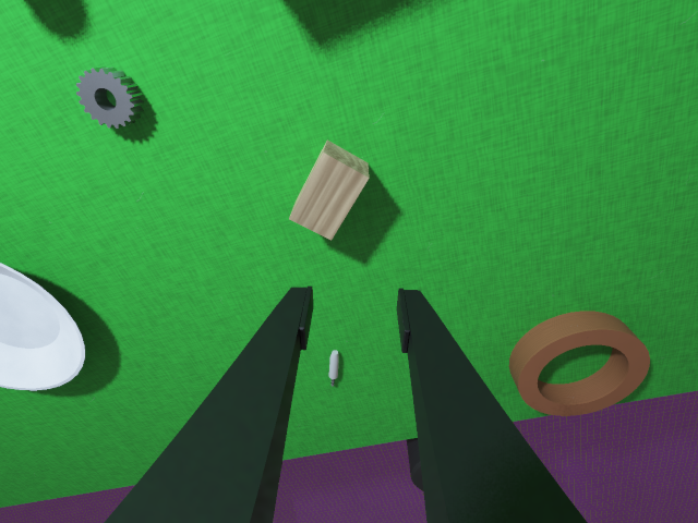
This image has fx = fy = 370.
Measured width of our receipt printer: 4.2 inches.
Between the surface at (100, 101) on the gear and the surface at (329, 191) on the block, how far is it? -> 6.1 inches.
